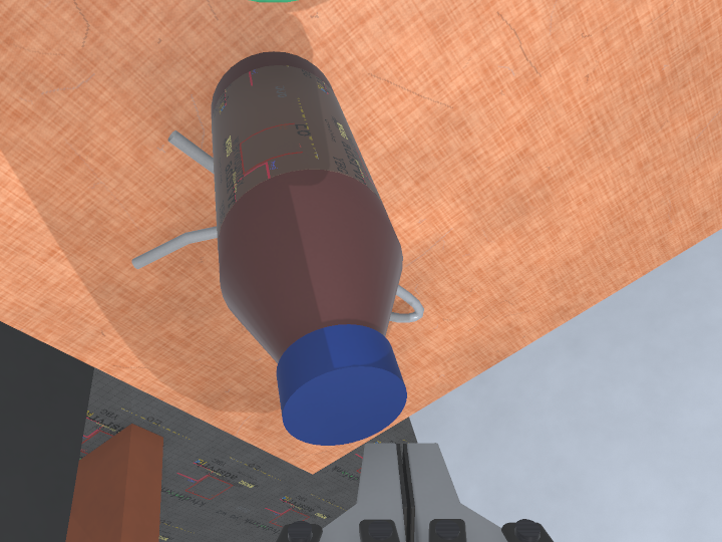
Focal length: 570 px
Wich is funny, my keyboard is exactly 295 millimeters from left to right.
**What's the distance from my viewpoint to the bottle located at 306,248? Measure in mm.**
I'd say 146 millimeters.

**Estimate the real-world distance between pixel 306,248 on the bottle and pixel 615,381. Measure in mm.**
It comes to 568 millimeters.

